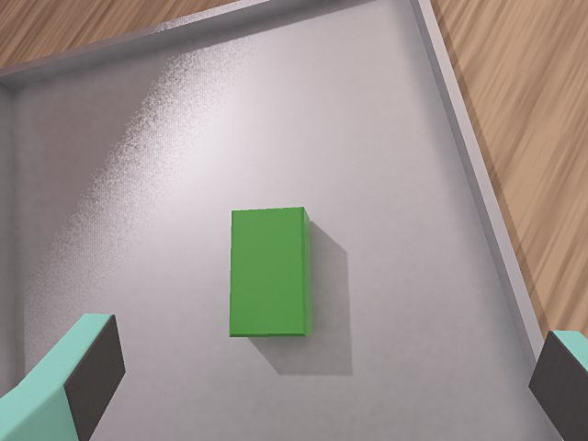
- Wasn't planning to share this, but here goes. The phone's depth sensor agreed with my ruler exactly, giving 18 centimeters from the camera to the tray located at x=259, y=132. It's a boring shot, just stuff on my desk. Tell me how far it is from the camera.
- 18 centimeters
